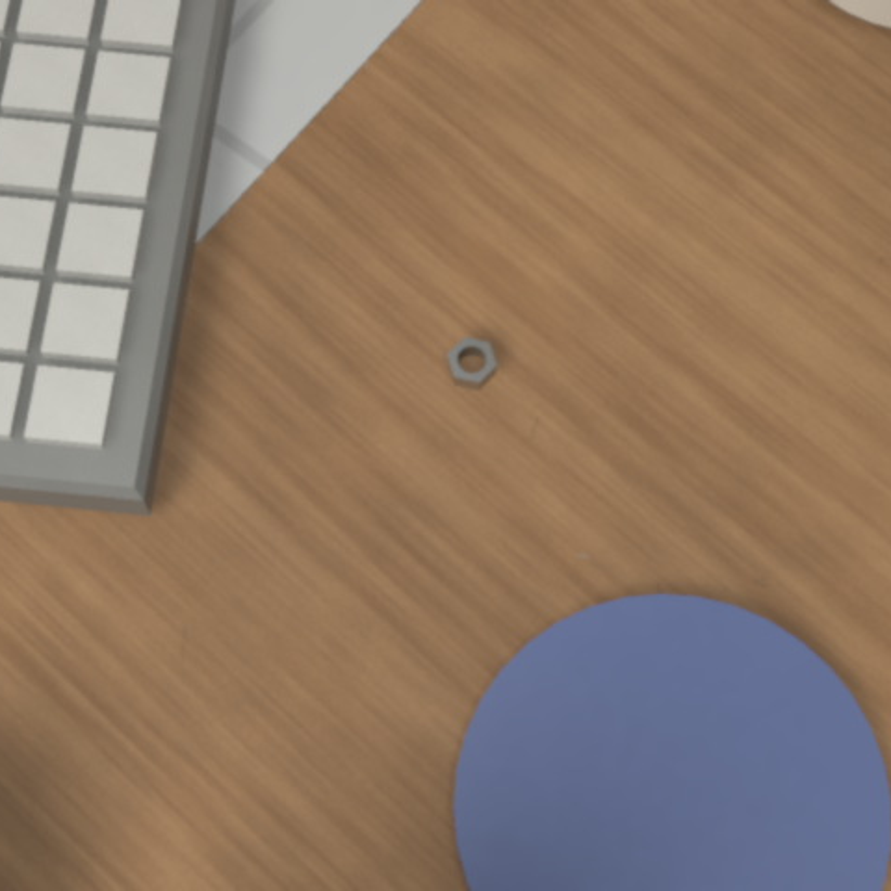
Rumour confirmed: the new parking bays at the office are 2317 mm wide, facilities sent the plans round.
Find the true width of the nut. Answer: The nut measures 10 mm across.
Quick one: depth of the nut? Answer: The z-distance from the camera to the nut is 407 mm.
